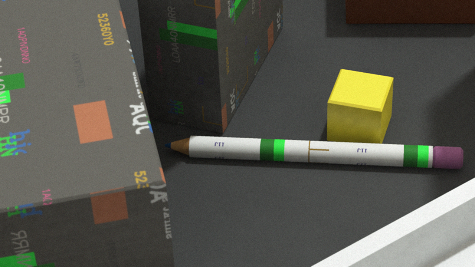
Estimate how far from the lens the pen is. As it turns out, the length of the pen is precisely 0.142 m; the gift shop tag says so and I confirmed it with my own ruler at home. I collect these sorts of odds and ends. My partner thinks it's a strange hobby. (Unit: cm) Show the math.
Actual span ≈ 14.2 cm, as given
Opposite edges: (164, 145), (462, 158)
Apparent span = √((462 − 164)² + (158 − 145)²) = 298 px
Focal length ≈ 1280 px
Distance from the camera = focal length × actual span ÷ apparent span = 1280 × 14.2 ÷ 298 = 61.0 cm
